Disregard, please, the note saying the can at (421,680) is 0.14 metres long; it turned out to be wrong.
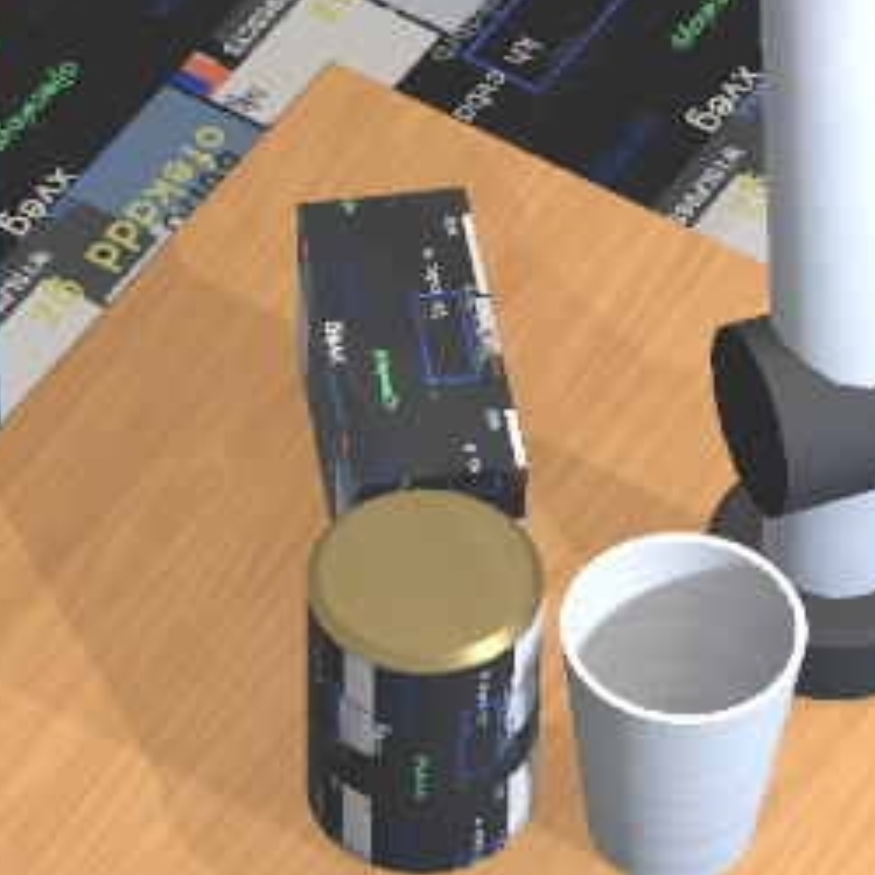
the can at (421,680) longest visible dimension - 0.12 metres
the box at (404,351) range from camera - 2.22 metres
